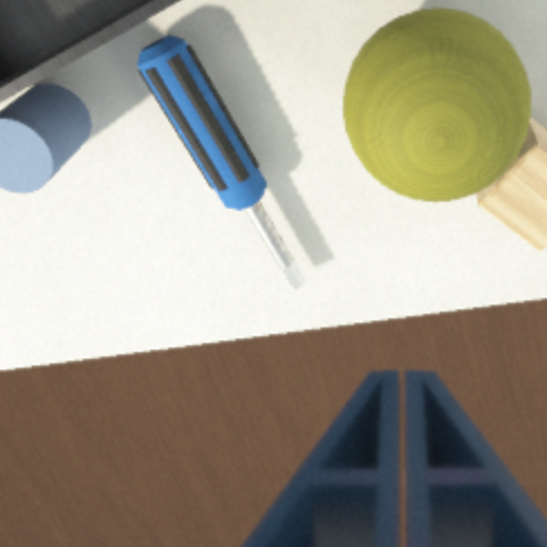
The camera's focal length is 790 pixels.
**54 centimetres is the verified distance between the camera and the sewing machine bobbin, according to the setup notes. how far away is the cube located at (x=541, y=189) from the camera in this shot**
24 centimetres

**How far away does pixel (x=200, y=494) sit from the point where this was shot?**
144 centimetres

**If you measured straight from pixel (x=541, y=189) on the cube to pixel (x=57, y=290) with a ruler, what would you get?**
19 centimetres

